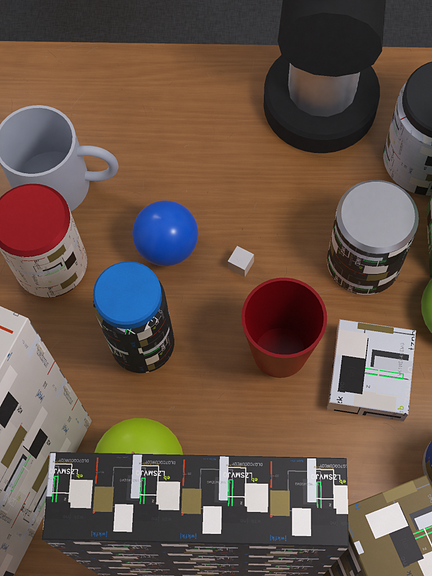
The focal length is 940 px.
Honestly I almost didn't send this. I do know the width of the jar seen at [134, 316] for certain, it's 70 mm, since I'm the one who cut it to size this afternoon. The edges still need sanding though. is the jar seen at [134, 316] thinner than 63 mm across nope
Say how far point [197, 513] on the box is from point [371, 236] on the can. I get 409 mm.
